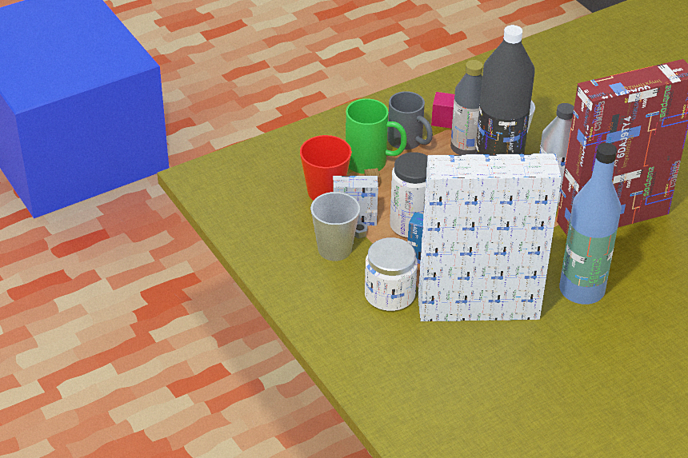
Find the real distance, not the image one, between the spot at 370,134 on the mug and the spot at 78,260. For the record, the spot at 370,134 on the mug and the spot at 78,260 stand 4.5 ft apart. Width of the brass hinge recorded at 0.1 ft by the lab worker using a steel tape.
No need to estimate: it's 4.5 ft.

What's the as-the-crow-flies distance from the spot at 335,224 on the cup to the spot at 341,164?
Straight line: 0.6 ft.

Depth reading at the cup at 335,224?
It's 8.9 ft away.

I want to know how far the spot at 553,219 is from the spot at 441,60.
Straight line: 7.4 ft.

